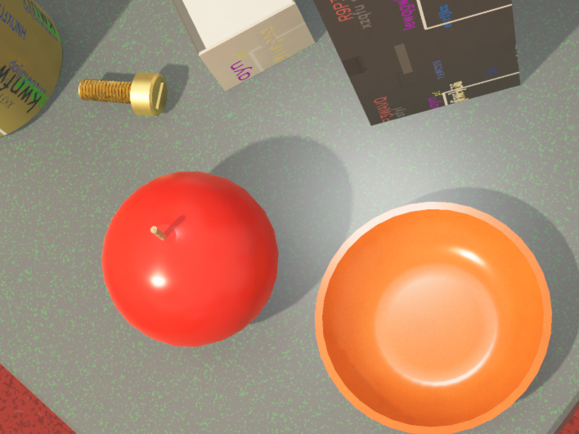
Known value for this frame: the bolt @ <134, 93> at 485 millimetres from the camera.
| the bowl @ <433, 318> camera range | 440 millimetres. |
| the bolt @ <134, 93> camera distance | 485 millimetres. |
